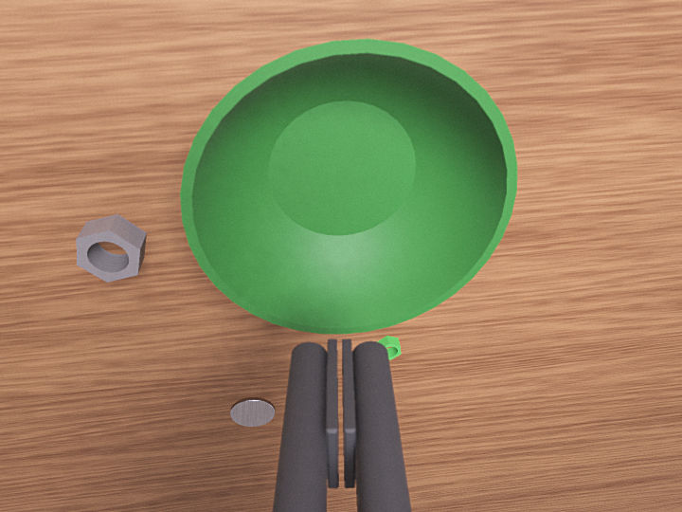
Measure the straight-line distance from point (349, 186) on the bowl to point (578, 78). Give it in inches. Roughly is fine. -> 3
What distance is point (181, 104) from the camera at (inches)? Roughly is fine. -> 5
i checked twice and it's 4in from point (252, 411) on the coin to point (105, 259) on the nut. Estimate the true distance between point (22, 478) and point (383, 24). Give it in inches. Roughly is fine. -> 10
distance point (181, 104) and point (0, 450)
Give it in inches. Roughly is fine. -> 8
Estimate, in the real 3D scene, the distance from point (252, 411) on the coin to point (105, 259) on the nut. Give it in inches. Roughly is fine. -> 4
